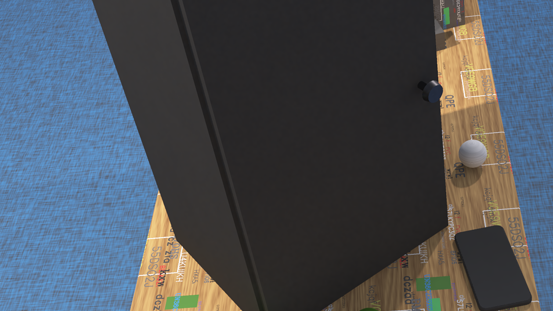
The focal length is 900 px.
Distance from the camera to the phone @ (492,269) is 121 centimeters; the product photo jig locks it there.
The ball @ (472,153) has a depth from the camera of 135 centimeters.
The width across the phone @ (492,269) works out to 7 centimeters.
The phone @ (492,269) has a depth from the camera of 121 centimeters.
